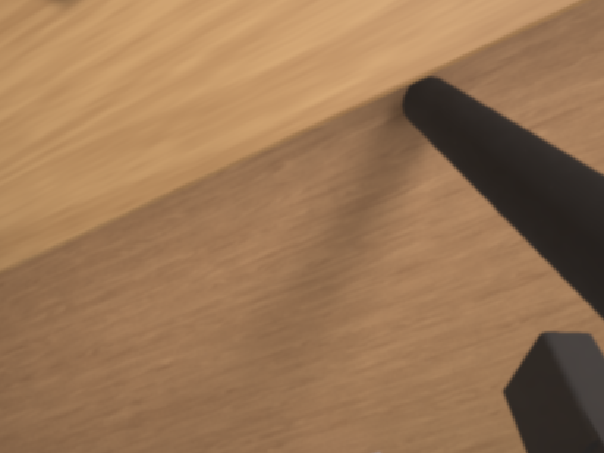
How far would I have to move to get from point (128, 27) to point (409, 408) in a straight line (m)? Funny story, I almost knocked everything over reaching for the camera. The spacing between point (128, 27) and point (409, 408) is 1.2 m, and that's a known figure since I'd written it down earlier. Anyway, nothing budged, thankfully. Straight line: 1.2 m.
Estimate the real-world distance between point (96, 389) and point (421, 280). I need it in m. Straight line: 0.751 m.
